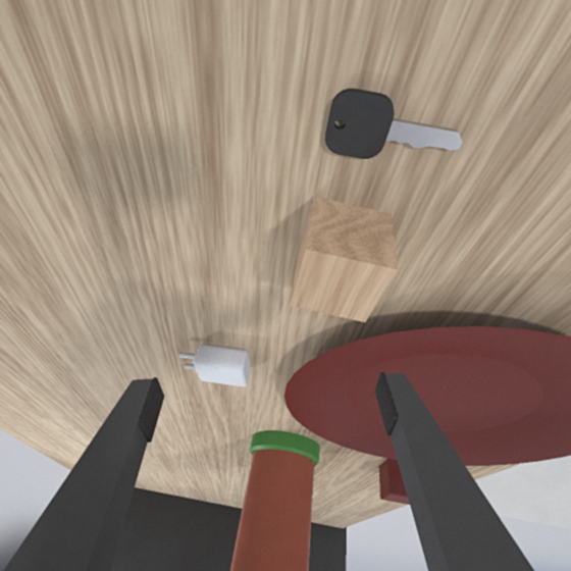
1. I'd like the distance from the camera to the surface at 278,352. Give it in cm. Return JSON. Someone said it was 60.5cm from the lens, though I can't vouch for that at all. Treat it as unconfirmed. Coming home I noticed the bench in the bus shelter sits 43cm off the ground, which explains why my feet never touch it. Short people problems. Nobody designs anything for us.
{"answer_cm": 25.8}
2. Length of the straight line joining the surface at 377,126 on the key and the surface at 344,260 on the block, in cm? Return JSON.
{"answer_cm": 5}
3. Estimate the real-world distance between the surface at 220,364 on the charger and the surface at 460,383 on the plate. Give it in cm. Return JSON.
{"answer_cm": 18.2}
